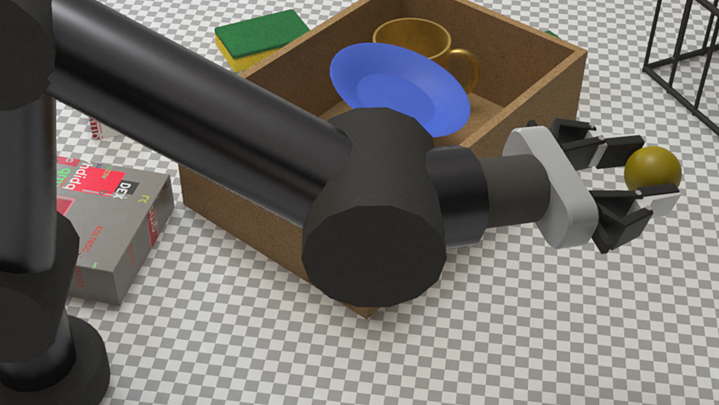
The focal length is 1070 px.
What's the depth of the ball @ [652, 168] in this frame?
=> About 31.5 inches from the camera.
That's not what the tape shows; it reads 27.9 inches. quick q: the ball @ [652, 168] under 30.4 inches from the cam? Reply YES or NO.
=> YES
